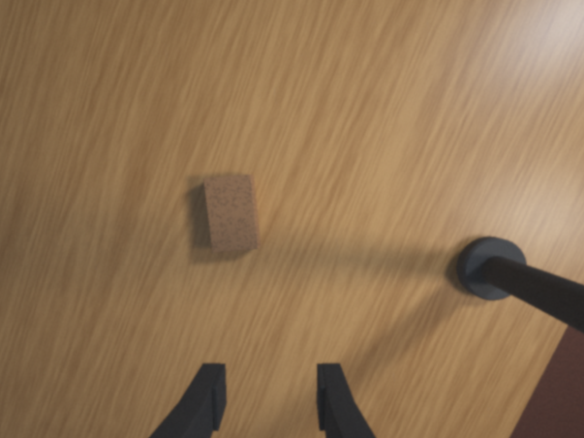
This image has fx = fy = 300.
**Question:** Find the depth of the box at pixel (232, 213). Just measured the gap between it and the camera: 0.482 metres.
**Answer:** 0.482 metres

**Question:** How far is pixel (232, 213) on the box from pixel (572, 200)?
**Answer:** 0.564 metres

